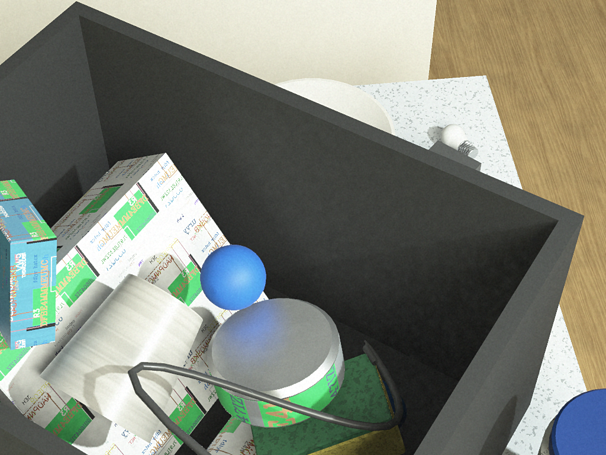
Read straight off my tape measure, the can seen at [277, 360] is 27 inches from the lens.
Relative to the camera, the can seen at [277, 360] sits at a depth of 27 inches.
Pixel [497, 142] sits 41 inches from the camera.
